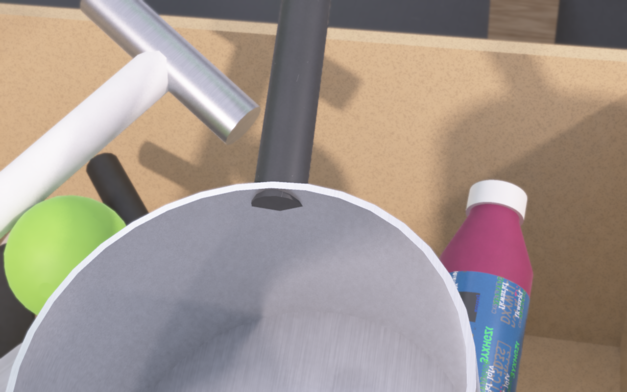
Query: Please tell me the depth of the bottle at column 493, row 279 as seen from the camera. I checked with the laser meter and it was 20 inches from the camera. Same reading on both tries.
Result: 20 inches.
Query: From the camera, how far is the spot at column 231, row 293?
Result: 18.6 inches.
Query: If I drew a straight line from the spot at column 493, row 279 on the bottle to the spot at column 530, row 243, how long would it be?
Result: 7.3 inches.
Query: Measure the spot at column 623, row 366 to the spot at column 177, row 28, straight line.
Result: 14.2 inches.
